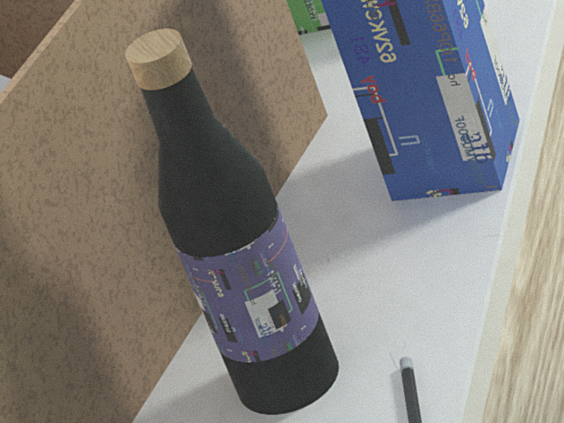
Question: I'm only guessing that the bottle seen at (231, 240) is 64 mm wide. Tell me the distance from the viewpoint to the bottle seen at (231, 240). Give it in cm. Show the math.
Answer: Real size ≈ 5.9 cm
Opposite edges: (172, 241), (275, 200)
Size in the image = sqrt((275 - 172)^2 + (241 - 200)^2) = 111 px
Focal length ≈ 2190 px
Distance from the camera = focal length * real size / size in the image = 2190 * 5.9 / 111 = 116.4 cm
